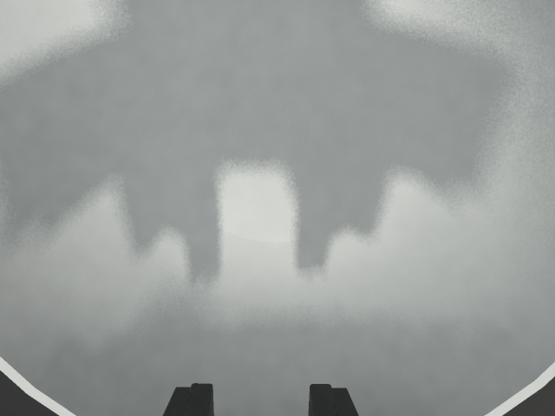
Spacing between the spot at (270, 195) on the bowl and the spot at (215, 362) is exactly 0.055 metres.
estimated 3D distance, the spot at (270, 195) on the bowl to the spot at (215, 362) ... 0.055 metres
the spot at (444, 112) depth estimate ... 0.13 metres
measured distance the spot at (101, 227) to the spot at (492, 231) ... 0.114 metres
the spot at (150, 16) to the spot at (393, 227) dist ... 0.096 metres
